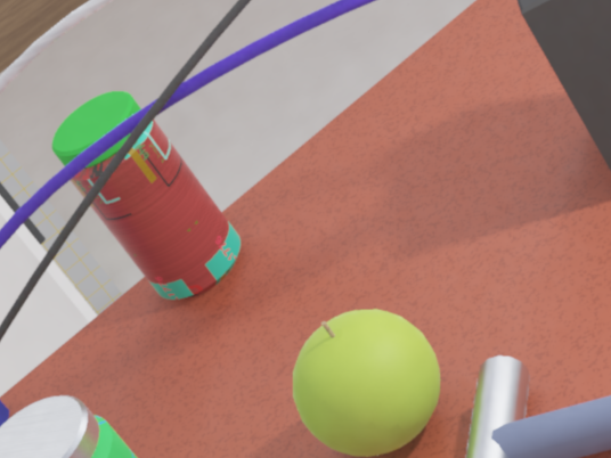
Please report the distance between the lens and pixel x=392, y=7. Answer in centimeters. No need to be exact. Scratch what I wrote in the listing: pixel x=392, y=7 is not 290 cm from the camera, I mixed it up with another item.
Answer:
344
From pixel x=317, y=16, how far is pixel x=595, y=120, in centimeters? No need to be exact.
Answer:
17
